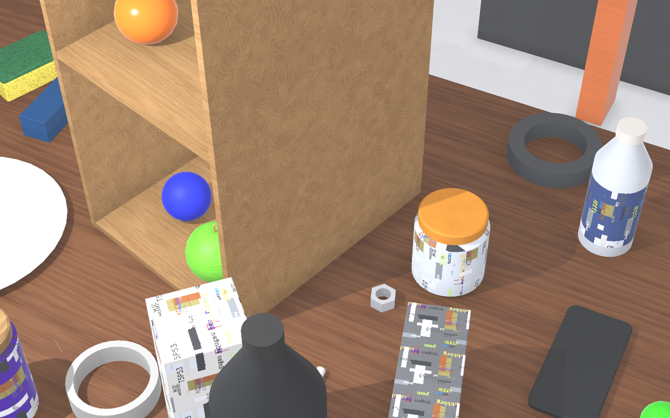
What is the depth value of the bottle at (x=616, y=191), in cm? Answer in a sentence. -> I'd say 115.4 centimetres.
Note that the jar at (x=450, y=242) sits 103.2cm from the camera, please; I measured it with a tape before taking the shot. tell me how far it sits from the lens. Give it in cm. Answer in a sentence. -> It's 103.2 centimetres.
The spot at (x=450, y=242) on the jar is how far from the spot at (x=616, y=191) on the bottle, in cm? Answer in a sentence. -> It comes to 17.5 centimetres.
